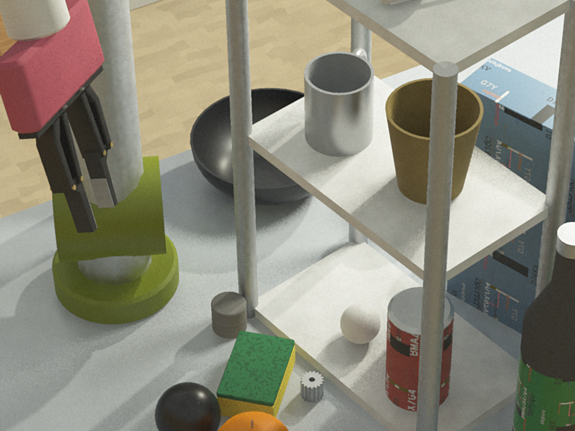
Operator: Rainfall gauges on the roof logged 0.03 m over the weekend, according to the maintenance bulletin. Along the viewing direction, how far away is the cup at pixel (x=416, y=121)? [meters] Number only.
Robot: 1.82
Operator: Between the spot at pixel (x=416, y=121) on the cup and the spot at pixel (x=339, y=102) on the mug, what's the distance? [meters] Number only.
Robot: 0.08
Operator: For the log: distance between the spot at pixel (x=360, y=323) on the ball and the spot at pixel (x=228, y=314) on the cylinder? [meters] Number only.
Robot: 0.14
